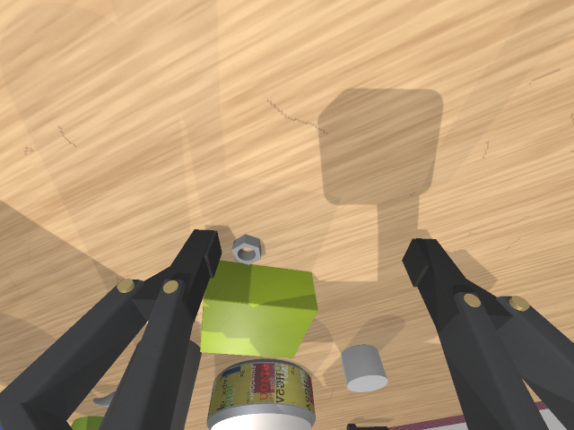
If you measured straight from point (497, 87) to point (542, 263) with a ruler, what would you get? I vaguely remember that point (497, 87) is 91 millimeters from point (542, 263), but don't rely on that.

I get 119 millimeters.

